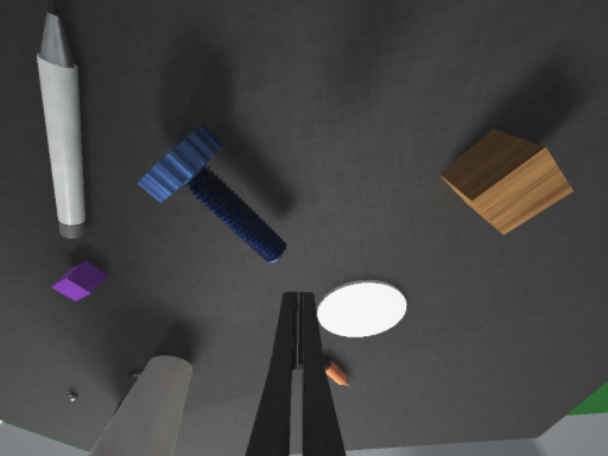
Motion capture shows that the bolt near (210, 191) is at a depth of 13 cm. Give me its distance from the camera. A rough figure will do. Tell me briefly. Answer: Using the given value, 13 cm.
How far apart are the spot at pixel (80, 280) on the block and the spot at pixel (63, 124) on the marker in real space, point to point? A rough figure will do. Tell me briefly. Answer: I get 13 cm.
